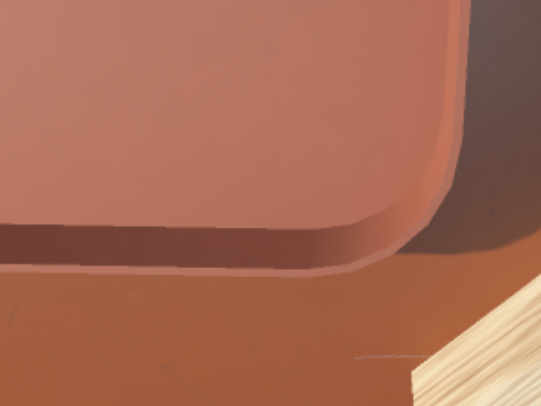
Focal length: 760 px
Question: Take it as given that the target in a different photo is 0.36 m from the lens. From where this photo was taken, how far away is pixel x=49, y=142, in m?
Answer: 0.23 m, roughly.

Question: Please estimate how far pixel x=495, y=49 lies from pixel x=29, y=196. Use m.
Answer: 0.144 m

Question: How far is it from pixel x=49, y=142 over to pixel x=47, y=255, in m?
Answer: Estimated: 0.034 m.

